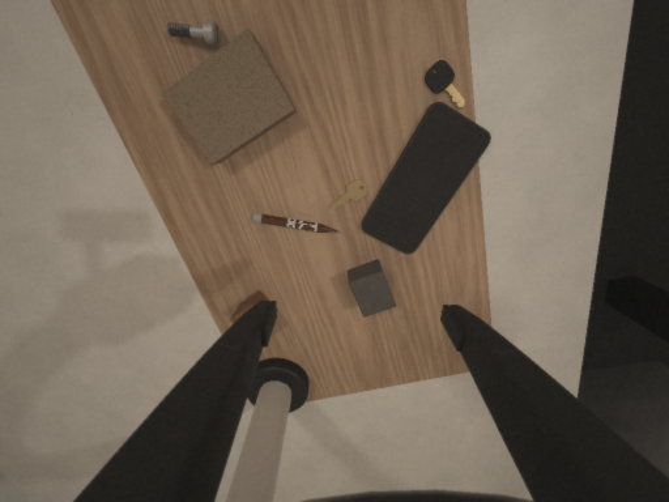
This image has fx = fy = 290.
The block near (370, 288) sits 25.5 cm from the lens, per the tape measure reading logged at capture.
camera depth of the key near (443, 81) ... 21.6 cm
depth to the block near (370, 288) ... 25.5 cm
